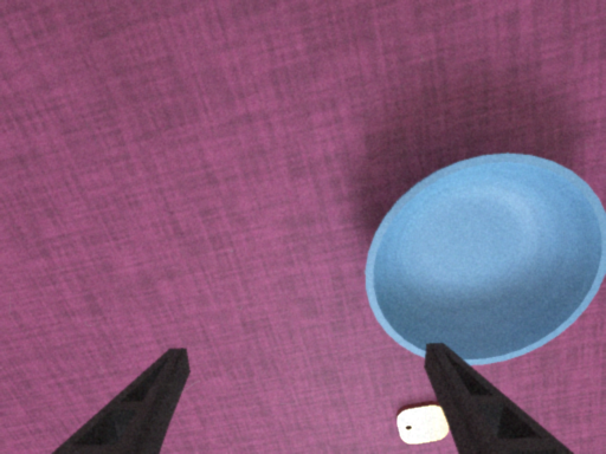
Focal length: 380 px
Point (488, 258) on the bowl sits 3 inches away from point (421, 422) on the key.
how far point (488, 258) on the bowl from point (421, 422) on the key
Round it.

3 inches

